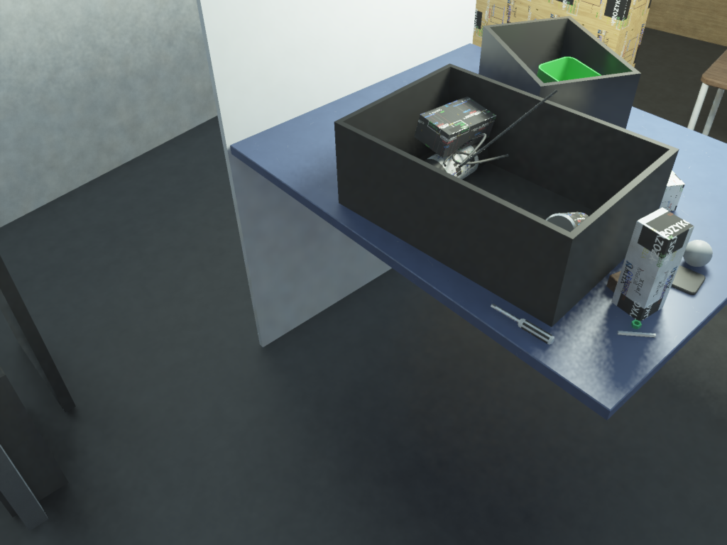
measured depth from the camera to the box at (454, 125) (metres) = 1.56
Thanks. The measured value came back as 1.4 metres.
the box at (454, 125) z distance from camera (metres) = 1.4
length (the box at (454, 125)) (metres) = 0.17
